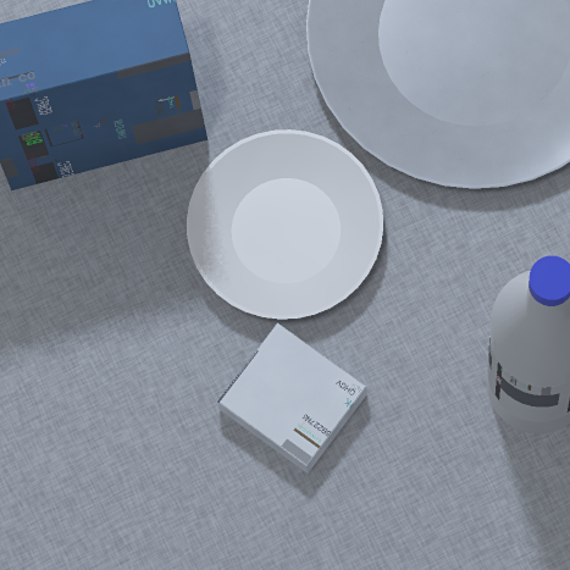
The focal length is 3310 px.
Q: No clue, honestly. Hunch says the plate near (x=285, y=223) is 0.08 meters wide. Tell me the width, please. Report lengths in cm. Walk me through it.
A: Distance ~ 247.8 cm
Edge pixels: (187, 224), (382, 224)
Span in the image = 382 - 187 = 195 px
Actual span = distance * span in the image / focal length = 247.8 * 195 / 3310 = 14.6 cm
